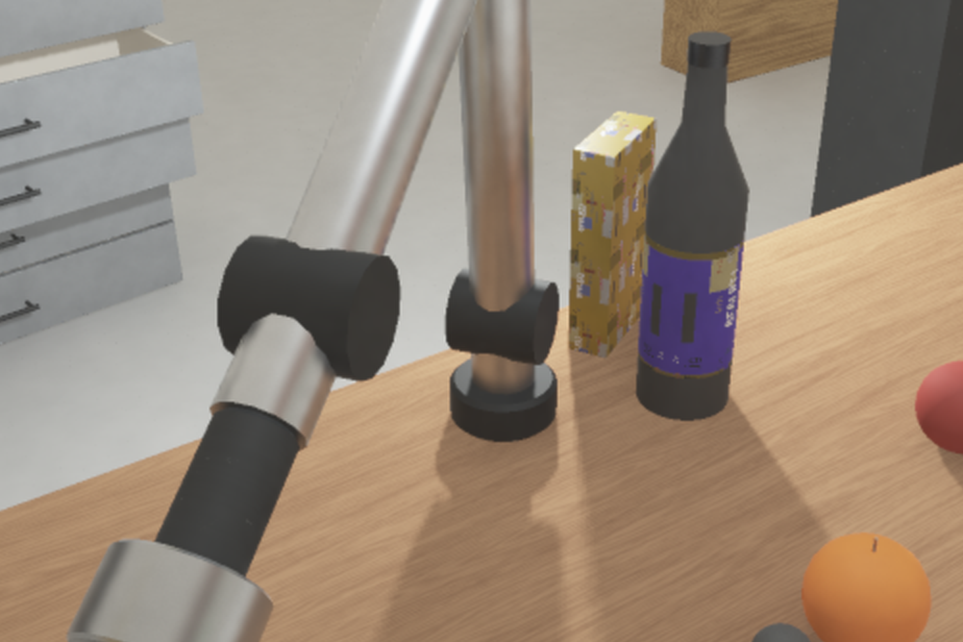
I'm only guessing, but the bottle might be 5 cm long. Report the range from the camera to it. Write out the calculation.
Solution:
Real size ≈ 30.6 cm
Endpoints: (676, 420), (713, 33)
Size in pixels = √((713 - 676)² + (420 - 33)²) = 389 px
Focal length ≈ 1280 px
Depth = focal length × real size / size in pixels = 1280 × 30.6 / 389 = 100.7 cm
